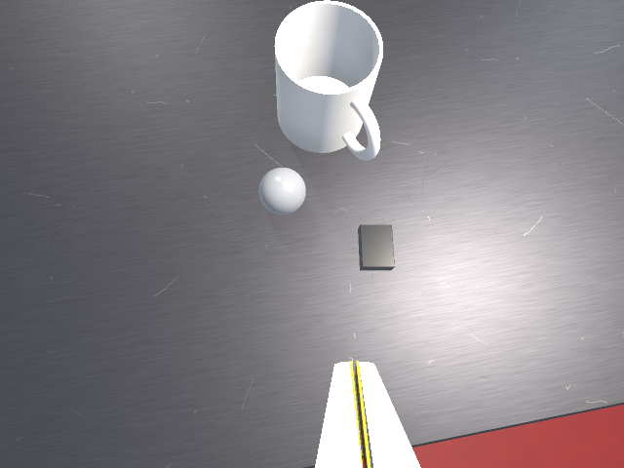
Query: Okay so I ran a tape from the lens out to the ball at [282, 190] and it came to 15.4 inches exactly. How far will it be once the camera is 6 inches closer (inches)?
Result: 9.4 inches
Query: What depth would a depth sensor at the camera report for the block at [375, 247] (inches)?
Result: 16 inches
